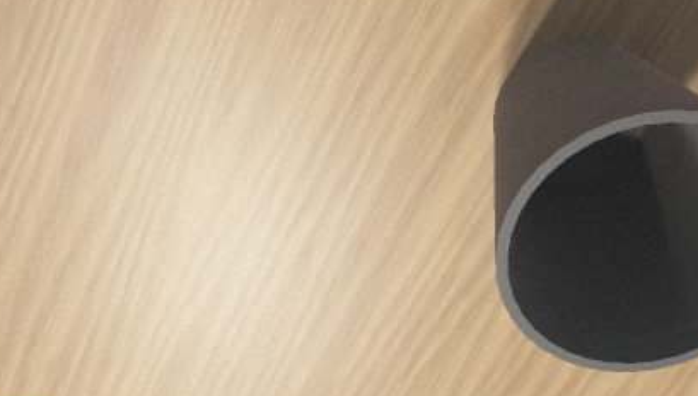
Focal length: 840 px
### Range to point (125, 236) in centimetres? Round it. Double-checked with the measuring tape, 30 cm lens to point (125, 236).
That's 30 cm.

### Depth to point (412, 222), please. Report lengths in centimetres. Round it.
That's 30 cm.

